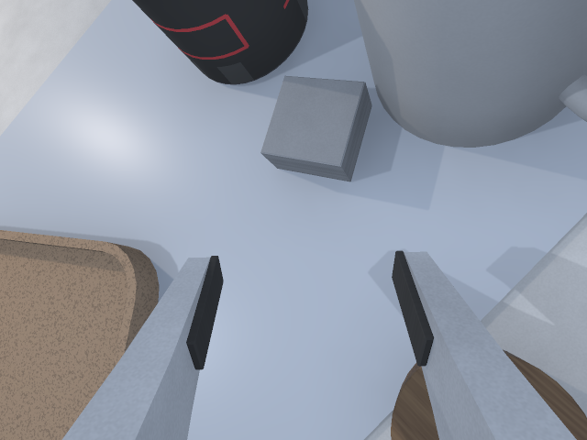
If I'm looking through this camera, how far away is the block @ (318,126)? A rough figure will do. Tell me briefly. Close to 16 cm.
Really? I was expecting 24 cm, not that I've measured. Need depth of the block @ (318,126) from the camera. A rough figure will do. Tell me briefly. Looks like 16 cm.
